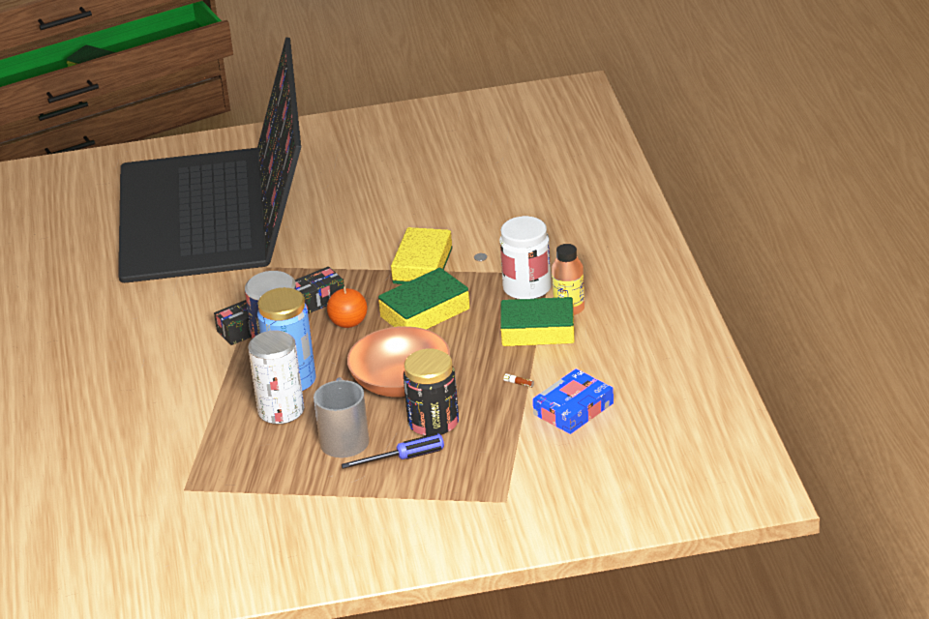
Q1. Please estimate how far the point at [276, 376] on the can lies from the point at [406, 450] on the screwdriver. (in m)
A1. Approximately 0.21 m.

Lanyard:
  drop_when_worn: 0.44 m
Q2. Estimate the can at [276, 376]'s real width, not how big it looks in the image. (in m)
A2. Approximately 0.06 m.

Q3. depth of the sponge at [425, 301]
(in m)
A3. Approximately 3.54 m.

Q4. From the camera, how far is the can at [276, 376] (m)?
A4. Approximately 3.33 m.

